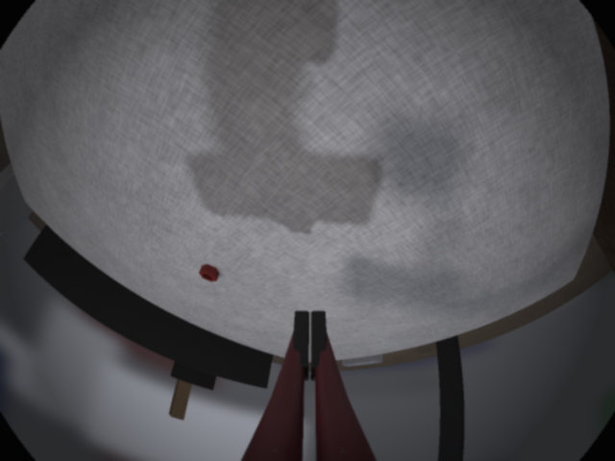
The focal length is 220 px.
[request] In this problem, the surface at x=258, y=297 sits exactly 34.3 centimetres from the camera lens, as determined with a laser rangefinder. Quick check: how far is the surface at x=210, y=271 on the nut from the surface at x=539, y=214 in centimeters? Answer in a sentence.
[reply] The Euclidean distance from the surface at x=210, y=271 on the nut to the surface at x=539, y=214 measures 42.3 centimetres.
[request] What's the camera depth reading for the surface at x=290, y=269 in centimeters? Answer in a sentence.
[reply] The distance from the camera to the surface at x=290, y=269 is 26.8 centimetres.
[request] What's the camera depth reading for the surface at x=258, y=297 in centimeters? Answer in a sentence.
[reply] Seen from the camera, the surface at x=258, y=297 lies at a depth of 34.3 centimetres.
